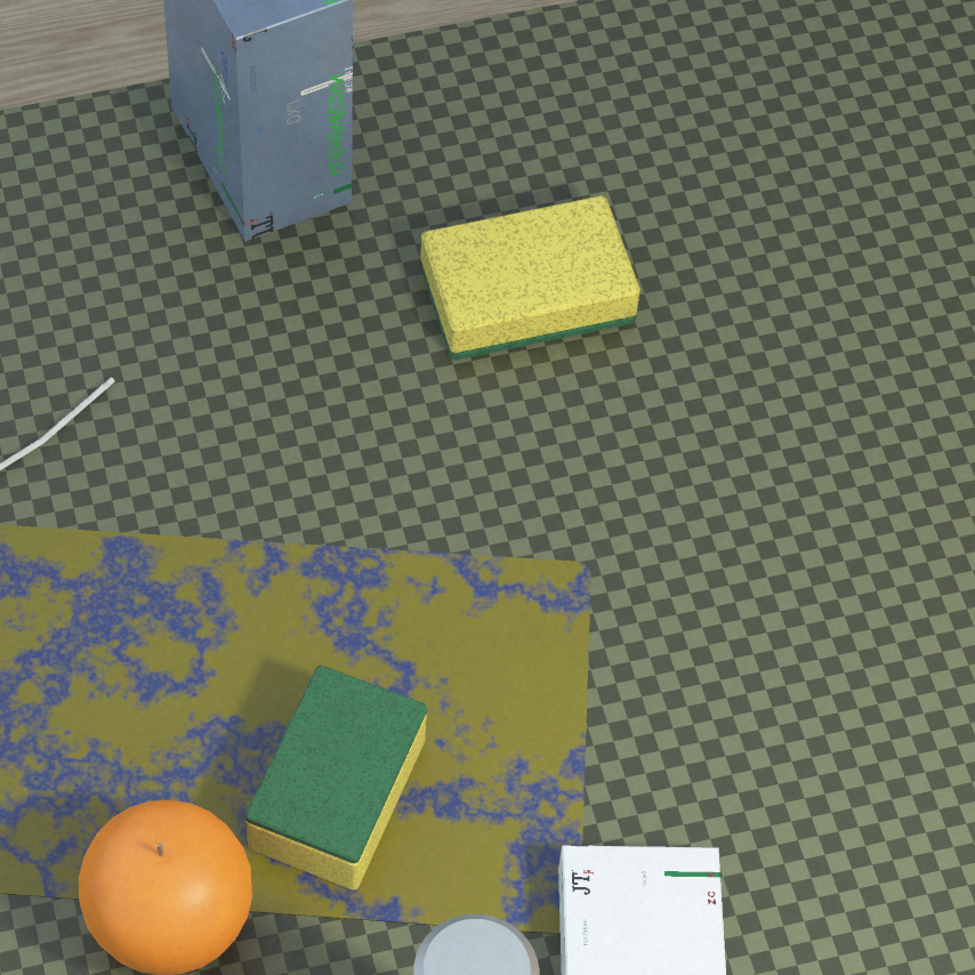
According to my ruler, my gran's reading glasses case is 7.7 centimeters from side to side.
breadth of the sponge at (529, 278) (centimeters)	7
